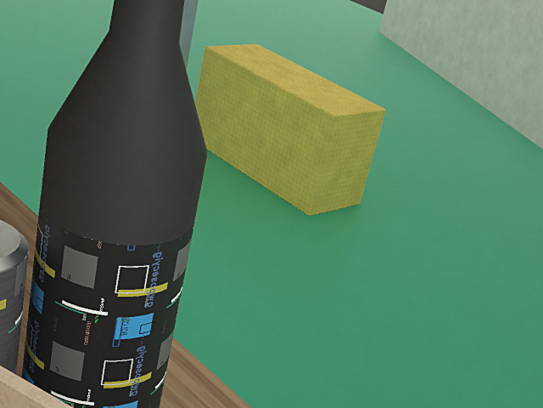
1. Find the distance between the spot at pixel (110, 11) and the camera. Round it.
452 cm
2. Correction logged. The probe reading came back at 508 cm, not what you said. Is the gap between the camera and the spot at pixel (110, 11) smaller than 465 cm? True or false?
False
